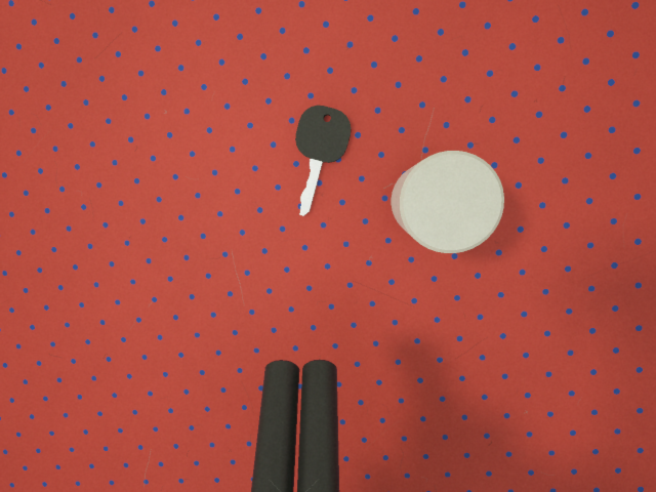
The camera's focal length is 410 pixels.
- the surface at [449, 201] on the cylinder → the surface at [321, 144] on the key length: 84 millimeters
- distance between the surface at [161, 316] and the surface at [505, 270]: 193 millimeters
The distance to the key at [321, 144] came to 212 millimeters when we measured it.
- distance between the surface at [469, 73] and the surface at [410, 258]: 98 millimeters
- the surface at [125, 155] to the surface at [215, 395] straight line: 146 millimeters
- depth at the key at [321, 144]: 212 millimeters
